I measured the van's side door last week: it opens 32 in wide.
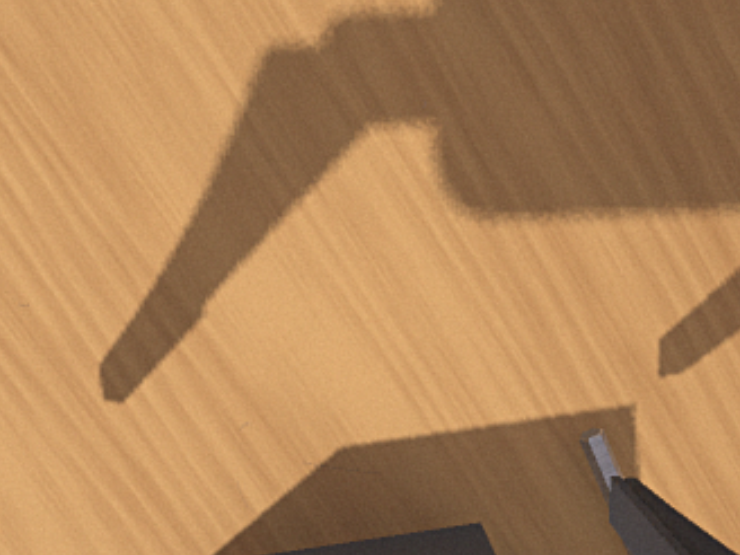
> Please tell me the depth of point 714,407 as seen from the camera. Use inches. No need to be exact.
7 in.
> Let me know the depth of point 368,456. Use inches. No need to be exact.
7 in.
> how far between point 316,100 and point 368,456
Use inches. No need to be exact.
3 in.
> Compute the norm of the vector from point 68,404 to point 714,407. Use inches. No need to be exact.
5 in.
